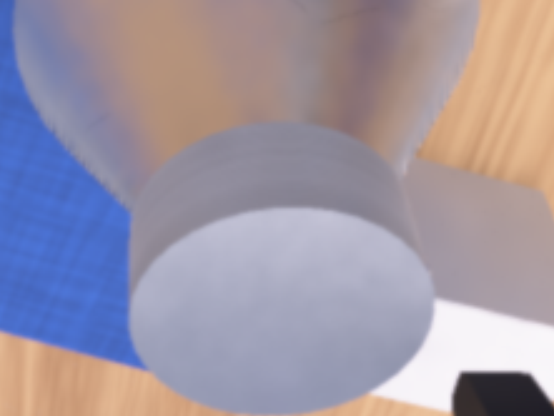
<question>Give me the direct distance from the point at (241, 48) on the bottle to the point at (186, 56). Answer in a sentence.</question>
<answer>It's about 0.006 m.</answer>
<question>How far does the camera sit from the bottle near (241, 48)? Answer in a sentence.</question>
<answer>The depth is 0.115 m.</answer>
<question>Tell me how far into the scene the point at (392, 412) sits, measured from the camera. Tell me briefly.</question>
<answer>Maybe 0.398 m.</answer>
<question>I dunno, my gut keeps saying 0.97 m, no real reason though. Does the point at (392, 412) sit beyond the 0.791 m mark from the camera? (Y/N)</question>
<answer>N</answer>
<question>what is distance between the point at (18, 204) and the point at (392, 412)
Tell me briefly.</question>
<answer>Close to 0.162 m.</answer>
